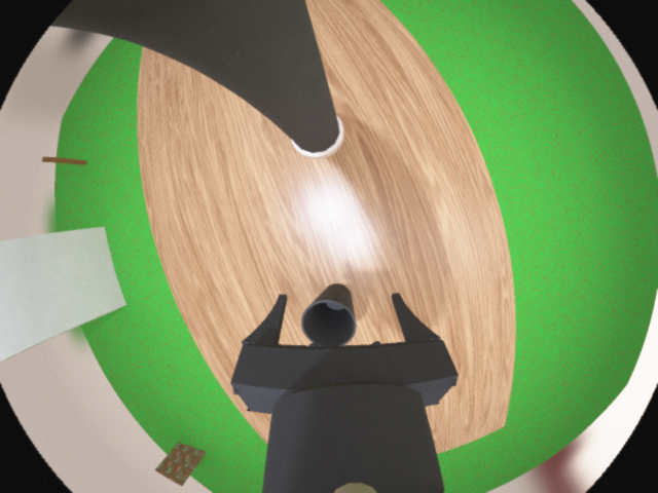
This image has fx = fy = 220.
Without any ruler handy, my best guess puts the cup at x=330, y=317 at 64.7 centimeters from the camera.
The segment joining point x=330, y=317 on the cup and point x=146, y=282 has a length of 166.3 centimeters.
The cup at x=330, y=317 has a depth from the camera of 35.5 centimeters.
